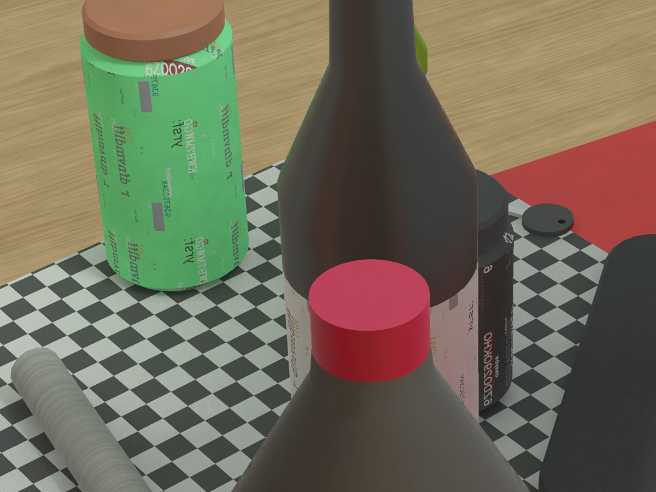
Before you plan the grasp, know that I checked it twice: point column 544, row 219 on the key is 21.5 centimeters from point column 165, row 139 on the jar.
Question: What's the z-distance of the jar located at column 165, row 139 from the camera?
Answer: 99.3 centimeters.

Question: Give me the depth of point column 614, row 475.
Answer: That's 90.7 centimeters.

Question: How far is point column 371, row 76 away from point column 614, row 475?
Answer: It comes to 25.6 centimeters.

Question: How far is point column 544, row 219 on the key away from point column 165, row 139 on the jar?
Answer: 21.5 centimeters

